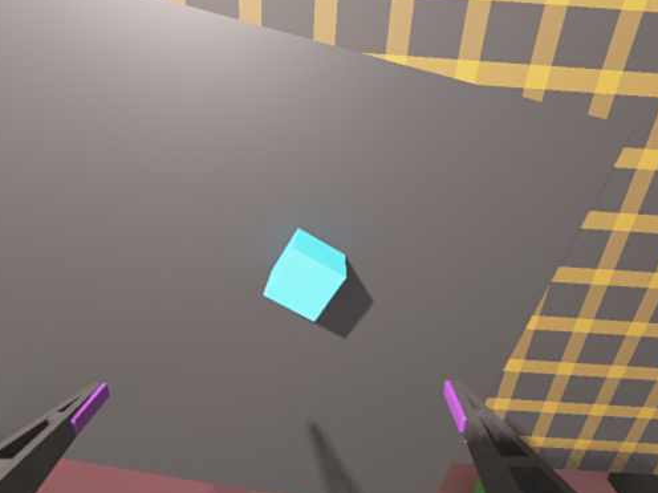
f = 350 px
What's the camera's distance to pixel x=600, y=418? 256 mm.
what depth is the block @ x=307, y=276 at 180 mm.
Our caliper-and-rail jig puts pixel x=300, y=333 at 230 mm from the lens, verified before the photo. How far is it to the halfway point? 115 mm.
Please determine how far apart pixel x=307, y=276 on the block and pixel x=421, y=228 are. 72 mm.
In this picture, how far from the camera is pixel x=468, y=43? 166 mm.
